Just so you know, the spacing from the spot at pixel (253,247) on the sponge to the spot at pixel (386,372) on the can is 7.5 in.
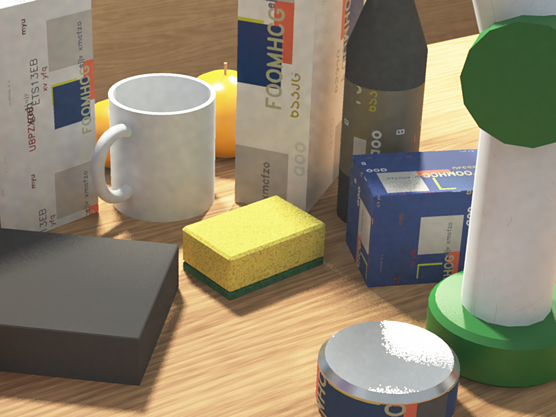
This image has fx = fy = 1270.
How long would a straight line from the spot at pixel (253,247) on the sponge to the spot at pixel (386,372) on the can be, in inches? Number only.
7.5
